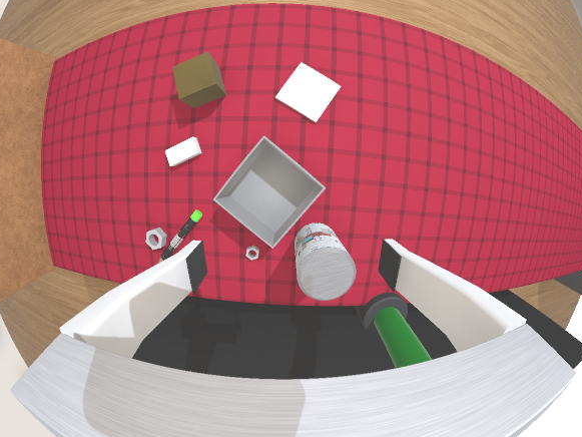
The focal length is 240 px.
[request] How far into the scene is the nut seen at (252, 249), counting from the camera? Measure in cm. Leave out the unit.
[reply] 35.7
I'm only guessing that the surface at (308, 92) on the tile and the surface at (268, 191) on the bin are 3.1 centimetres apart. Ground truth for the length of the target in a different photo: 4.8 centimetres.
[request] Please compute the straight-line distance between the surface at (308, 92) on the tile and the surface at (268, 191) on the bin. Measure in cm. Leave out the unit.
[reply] 16.1
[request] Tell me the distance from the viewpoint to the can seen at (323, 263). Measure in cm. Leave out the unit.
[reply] 24.3
